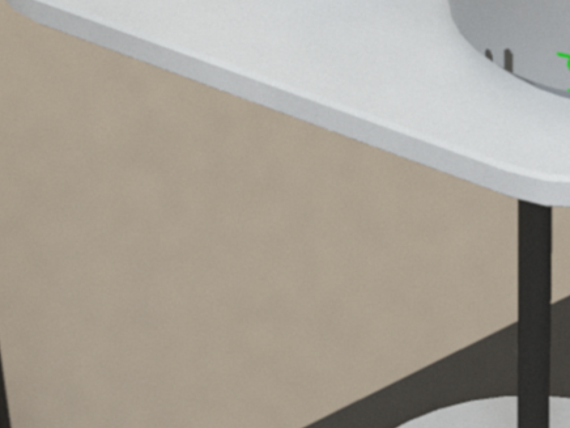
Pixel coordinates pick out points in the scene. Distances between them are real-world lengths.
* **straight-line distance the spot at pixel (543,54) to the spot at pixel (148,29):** 9.4 cm.
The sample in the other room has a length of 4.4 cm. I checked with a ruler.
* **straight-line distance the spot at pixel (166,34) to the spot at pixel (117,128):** 191.1 cm.
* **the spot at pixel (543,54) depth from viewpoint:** 54.7 cm.
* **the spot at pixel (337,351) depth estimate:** 219.8 cm.
